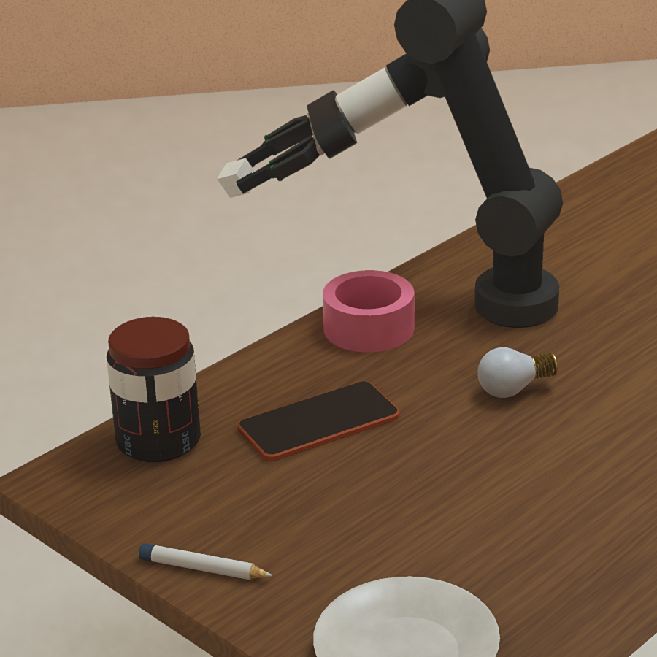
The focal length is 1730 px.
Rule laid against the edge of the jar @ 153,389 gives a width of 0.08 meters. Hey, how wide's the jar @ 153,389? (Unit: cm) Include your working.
Physical span ≈ 8.0 cm (as stated)
So the width is 8.0 cm.
